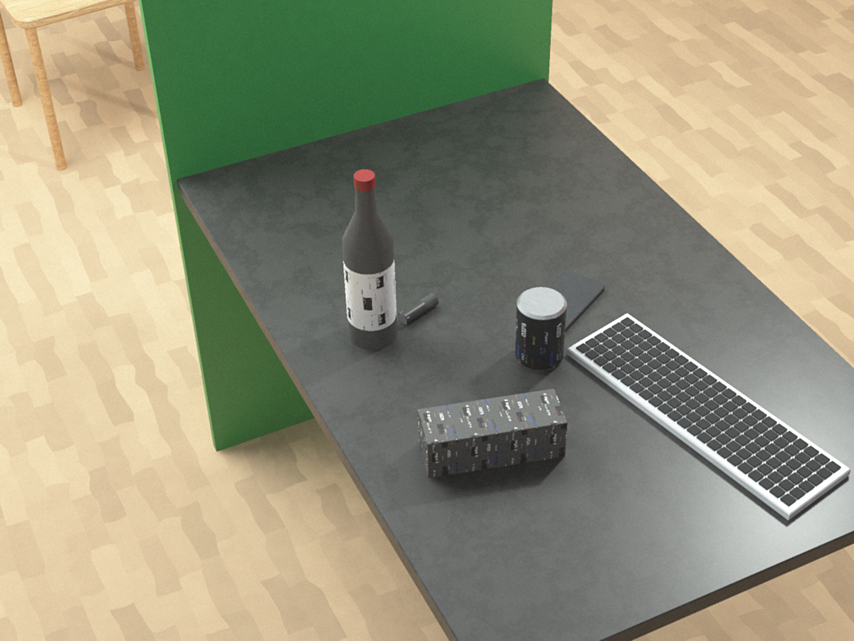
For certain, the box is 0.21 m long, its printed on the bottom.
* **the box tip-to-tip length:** 0.21 m
